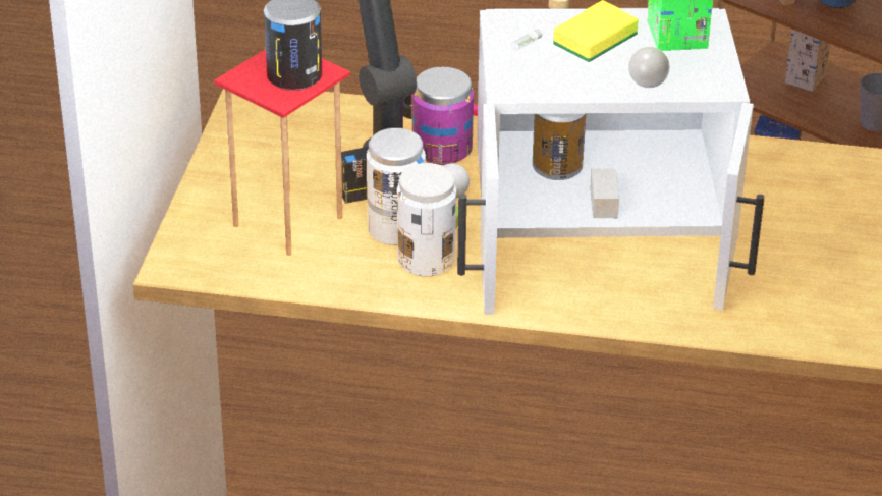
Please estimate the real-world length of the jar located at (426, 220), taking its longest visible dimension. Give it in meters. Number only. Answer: 0.16
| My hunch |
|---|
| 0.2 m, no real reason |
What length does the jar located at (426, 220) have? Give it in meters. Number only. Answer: 0.16
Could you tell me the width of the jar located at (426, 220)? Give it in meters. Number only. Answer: 0.08
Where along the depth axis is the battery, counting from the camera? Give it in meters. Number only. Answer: 2.87
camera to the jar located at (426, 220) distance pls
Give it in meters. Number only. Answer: 2.75
